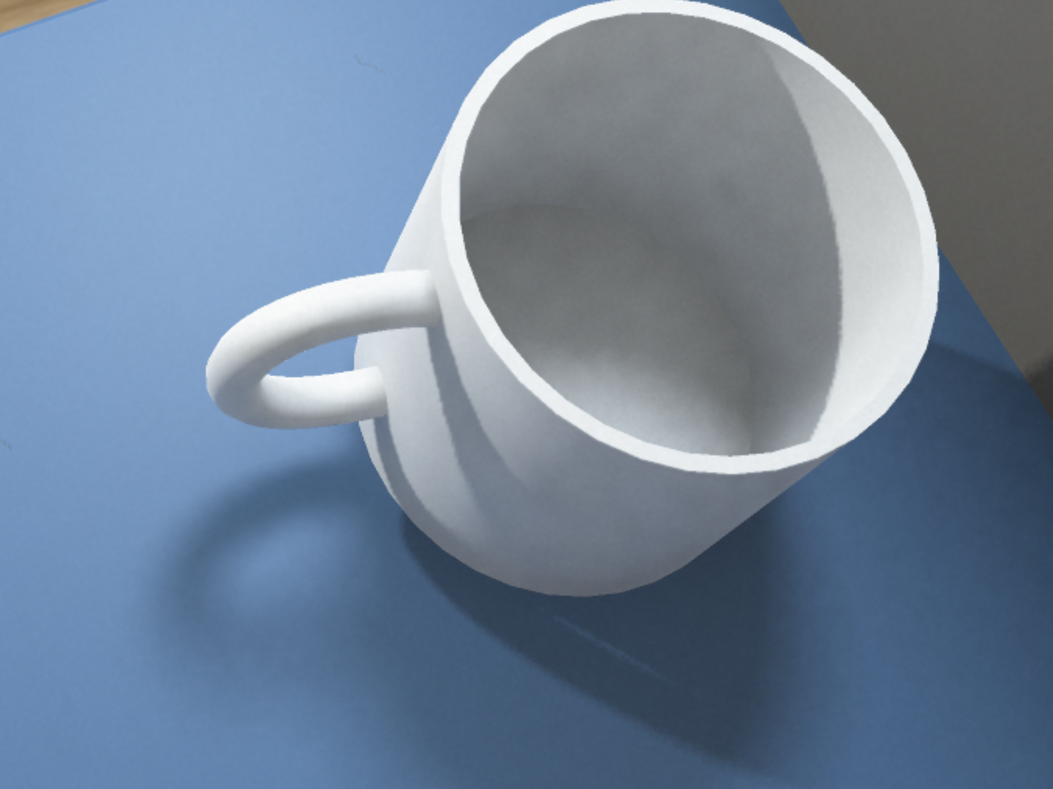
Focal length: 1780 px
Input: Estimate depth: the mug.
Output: approx. 0.387 m
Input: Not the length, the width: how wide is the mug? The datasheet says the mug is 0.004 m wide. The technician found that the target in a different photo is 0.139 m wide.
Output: That 0.004 m doesn't fit this picture. I'd estimate 0.081 m.
